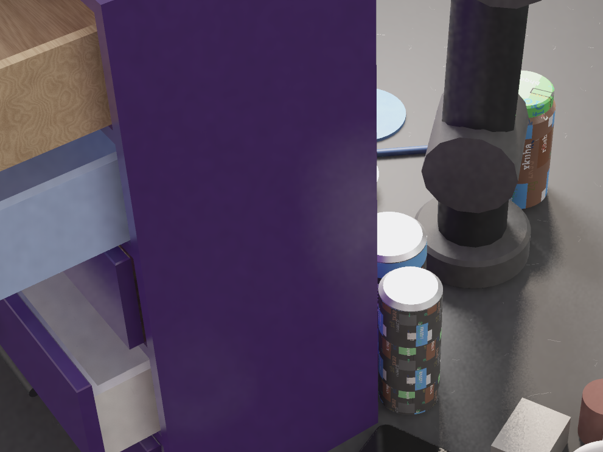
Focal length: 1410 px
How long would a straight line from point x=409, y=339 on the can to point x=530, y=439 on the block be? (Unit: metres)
0.128 metres
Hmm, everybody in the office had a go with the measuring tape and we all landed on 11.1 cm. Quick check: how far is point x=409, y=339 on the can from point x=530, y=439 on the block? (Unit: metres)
0.111 metres
